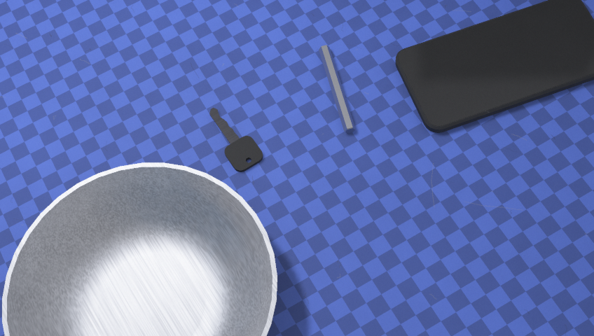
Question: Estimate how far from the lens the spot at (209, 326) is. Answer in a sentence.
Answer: The spot at (209, 326) sits about 54.2 cm away.

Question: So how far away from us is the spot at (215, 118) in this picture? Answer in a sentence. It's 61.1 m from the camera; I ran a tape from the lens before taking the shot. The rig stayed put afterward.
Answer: 61.1 m can't be right. It looks like about 61.1 cm.

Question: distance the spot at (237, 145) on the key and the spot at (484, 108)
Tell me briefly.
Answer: ~17.9 cm

